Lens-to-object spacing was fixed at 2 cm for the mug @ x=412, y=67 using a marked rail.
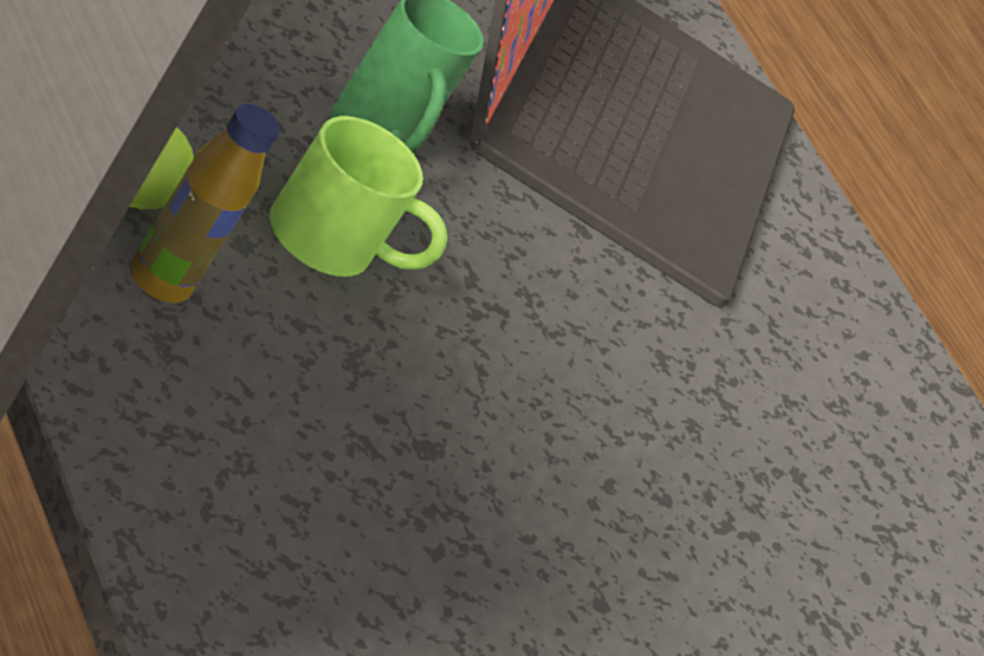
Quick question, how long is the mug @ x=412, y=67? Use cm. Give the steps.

2 cm can't be right, so I'll go by the picture.
Depth ≈ 200.5 cm
Edge pixels: (378, 124), (452, 3)
Size in the image = √((452 - 378)² + (124 - 3)²) = 142 px
Focal length ≈ 2840 px
Real size = depth · size in the image / focal length = 200.5 · 142 / 2840 = 10.0 cm
